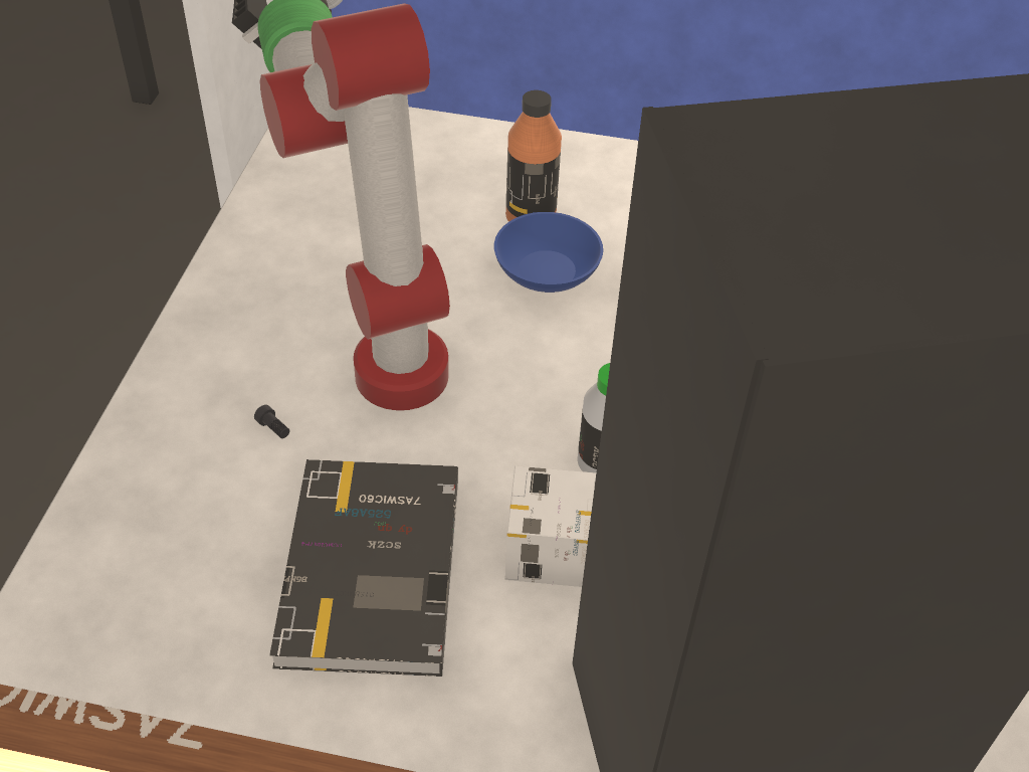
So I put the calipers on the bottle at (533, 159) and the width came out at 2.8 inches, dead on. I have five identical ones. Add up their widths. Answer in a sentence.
That would be 14 inches.
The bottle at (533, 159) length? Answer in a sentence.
Along its longest axis, the bottle at (533, 159) measures 6.6 inches.
